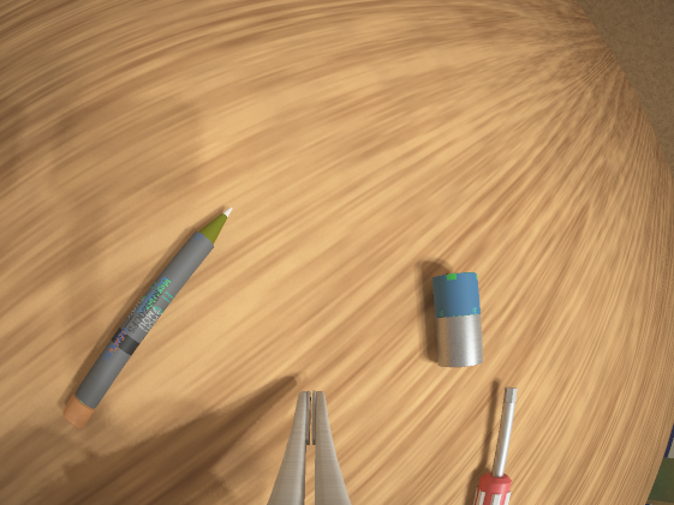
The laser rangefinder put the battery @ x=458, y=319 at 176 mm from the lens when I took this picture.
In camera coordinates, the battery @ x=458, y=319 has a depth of 176 mm.
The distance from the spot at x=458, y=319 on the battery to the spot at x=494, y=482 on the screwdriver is 114 mm.
